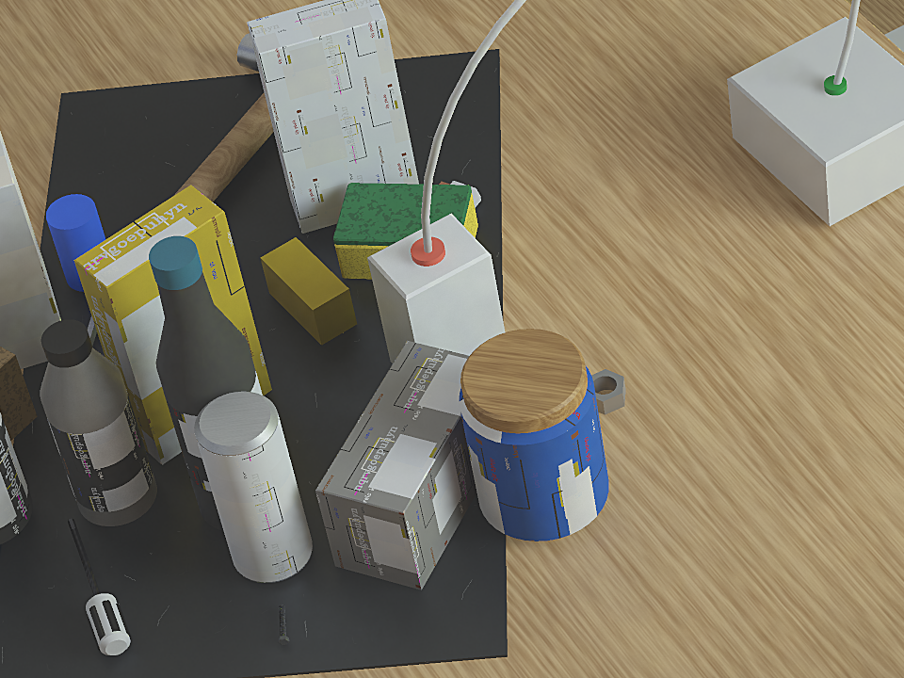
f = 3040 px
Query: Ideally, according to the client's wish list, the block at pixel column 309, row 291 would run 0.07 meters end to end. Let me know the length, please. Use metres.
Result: Around 0.08 meters.
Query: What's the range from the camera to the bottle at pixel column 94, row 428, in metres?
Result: Around 1.95 meters.
